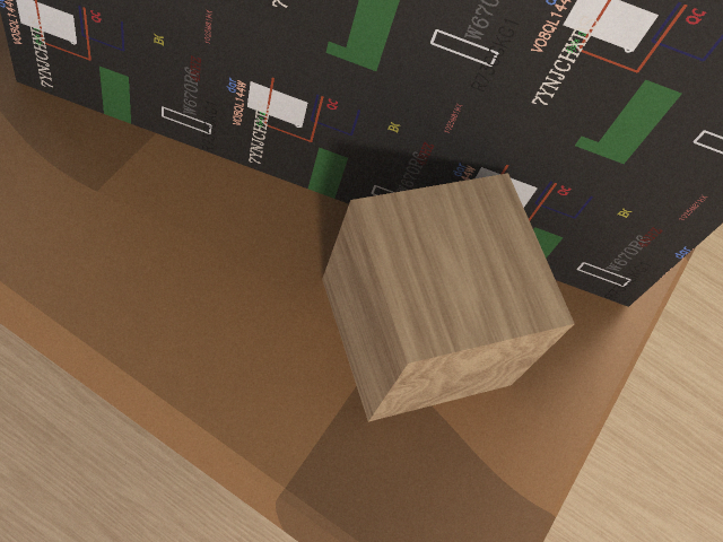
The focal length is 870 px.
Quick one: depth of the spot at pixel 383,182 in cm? It's 23cm away.
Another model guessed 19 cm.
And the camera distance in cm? About 23cm.
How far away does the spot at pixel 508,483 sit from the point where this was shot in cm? Around 21.6cm.
